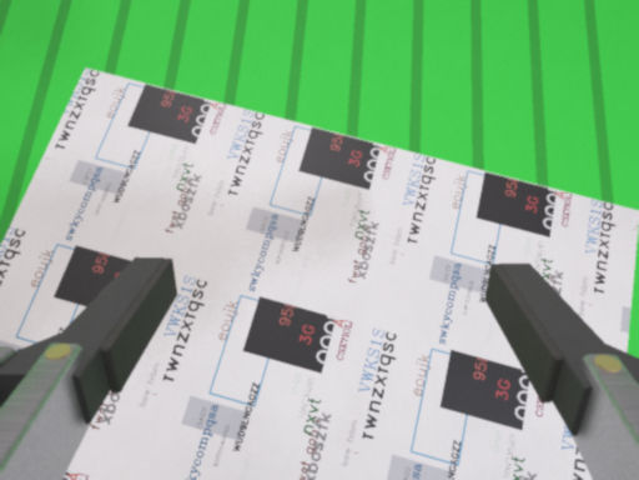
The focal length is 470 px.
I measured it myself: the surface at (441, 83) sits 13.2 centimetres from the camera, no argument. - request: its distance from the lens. The surface at (441, 83) is at a depth of 13.2 centimetres.
